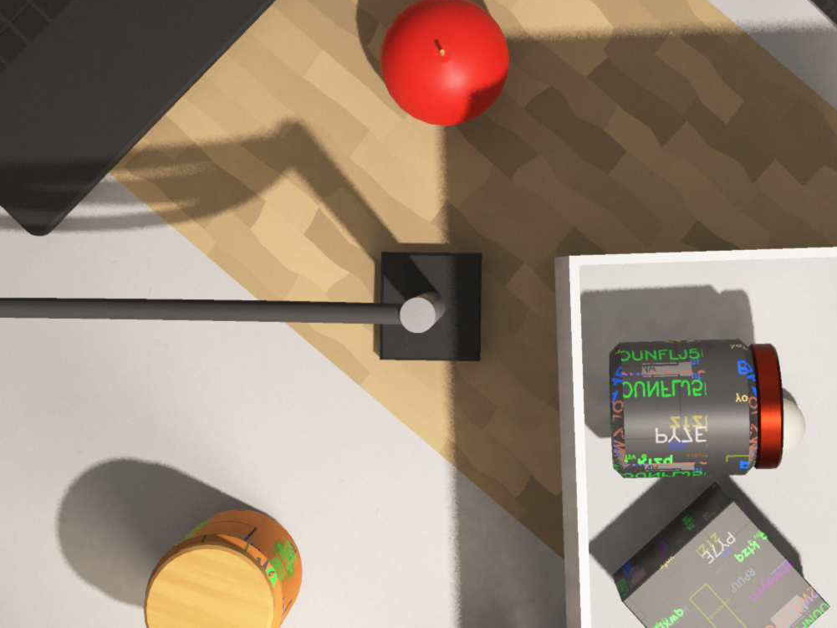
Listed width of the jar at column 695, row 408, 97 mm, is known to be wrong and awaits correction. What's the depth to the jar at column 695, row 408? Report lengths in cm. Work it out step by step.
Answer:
True size ≈ 9.7 cm
Opposite edges: (609, 410), (782, 405)
Size in pixels = √((782 − 609)² + (410 − 405)²) = 173 px
Focal length ≈ 1740 px
Distance = focal length × true size / size in pixels = 1740 × 9.7 / 173 = 97.6 cm
